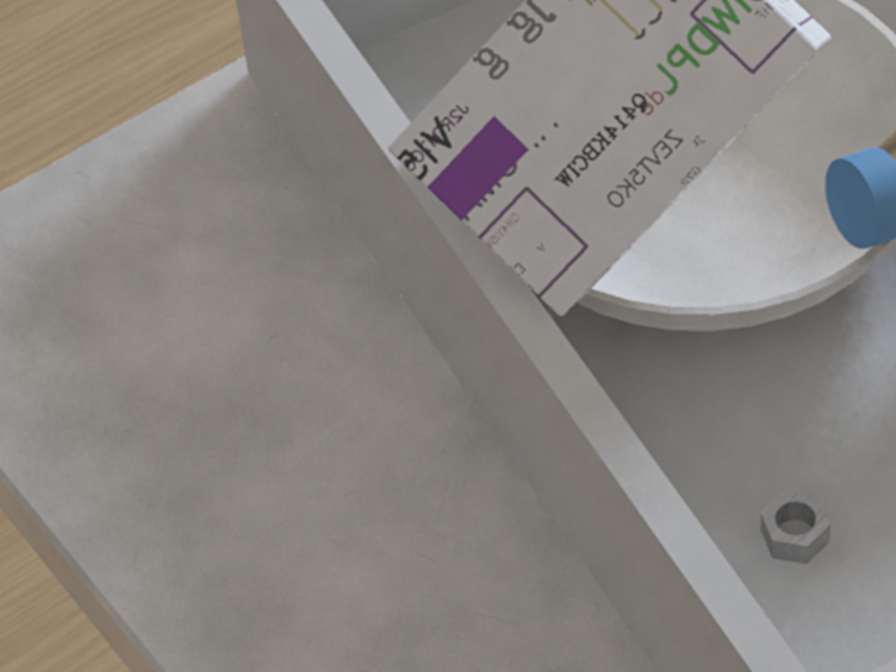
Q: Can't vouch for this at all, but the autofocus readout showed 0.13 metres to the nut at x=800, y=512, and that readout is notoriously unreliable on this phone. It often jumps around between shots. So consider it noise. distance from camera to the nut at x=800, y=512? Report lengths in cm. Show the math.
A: Real size ≈ 2.1 cm
Opposite edges: (761, 527), (829, 527)
Apparent size = 829 - 761 = 68 px
Focal length ≈ 3200 px
Distance = focal length × real size / apparent size = 3200 × 2.1 / 68 = 98.8 cm
